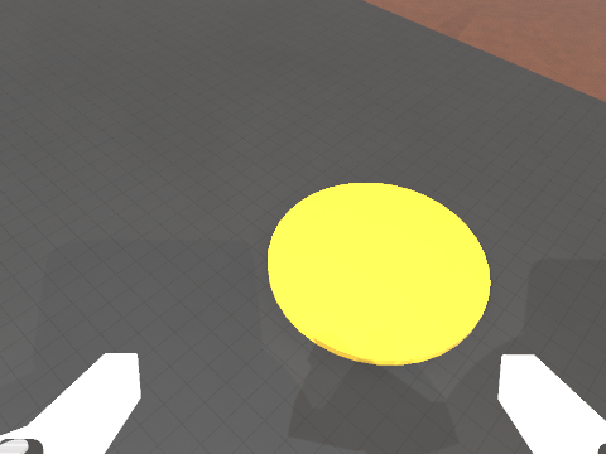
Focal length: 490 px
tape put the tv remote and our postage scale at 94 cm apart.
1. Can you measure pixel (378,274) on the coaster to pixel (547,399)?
about 13.4 cm
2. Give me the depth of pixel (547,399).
about 9.3 cm
